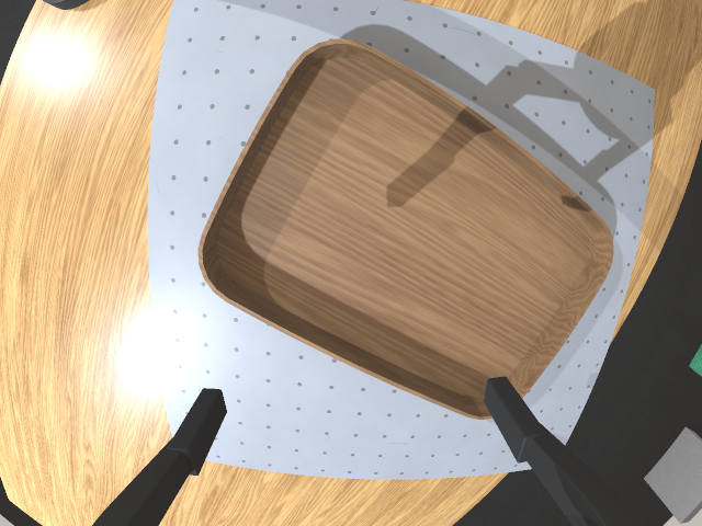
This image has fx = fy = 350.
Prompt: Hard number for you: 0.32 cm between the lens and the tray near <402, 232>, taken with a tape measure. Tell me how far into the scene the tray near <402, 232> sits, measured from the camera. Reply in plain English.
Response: 0.32 cm can't be right. It looks like about 22.5 cm.

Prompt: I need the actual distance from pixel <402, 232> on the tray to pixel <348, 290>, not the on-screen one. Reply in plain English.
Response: 5.2 cm or so.

